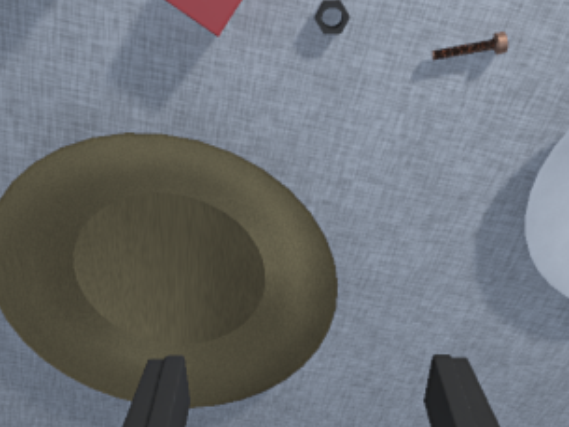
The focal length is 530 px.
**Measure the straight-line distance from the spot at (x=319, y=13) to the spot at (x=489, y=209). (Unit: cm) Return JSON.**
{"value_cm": 16.7}

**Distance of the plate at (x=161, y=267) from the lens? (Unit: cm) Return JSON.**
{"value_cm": 36.7}

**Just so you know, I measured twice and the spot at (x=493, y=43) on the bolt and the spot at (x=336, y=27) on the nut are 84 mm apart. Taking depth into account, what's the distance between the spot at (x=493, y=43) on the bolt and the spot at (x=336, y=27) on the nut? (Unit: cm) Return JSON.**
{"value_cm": 8.4}

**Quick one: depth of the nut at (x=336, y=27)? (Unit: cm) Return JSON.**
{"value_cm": 27.6}

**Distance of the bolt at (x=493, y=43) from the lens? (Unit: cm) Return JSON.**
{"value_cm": 27.6}

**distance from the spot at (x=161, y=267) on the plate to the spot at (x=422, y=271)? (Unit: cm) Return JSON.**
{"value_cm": 18}

